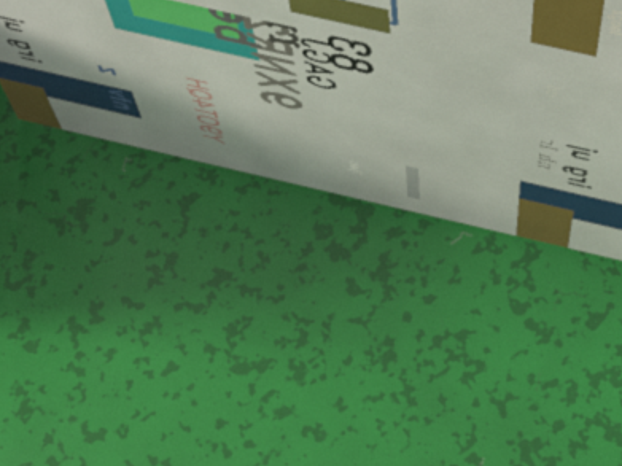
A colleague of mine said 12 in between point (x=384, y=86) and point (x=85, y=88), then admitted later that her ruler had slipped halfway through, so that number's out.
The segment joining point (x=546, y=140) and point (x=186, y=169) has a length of 5 in.
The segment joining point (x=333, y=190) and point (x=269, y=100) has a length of 2 in.
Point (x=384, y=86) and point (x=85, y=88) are 4 in apart.
